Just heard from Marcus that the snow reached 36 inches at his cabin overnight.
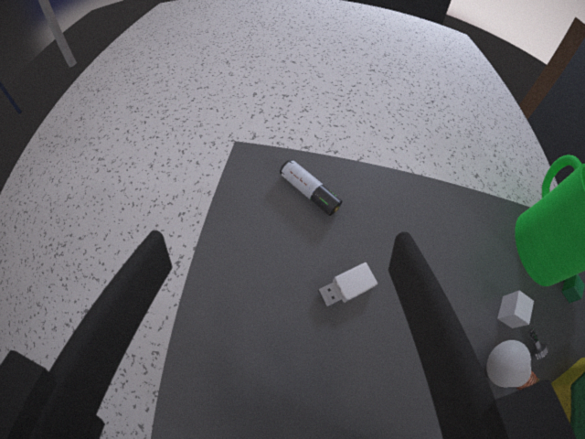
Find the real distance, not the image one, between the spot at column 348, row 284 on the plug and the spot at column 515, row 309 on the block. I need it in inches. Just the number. 5.2
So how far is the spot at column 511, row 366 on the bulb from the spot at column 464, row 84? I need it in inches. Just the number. 14.1
